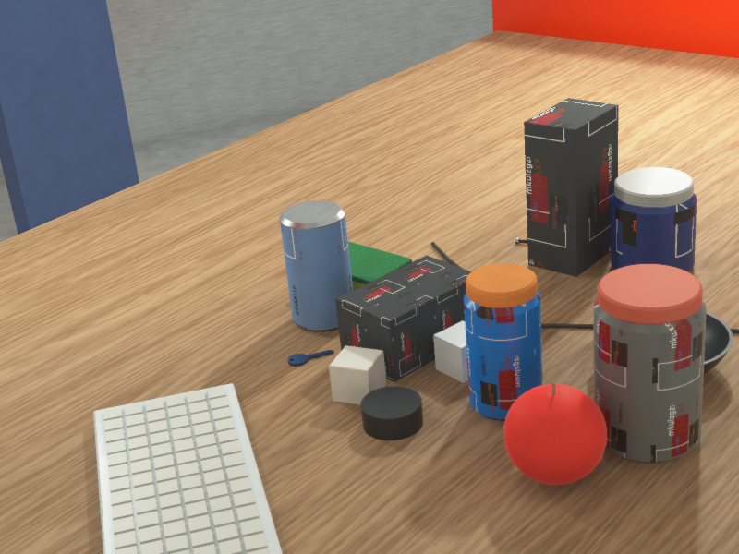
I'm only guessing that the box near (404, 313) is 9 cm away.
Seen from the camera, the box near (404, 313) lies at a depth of 109 cm.
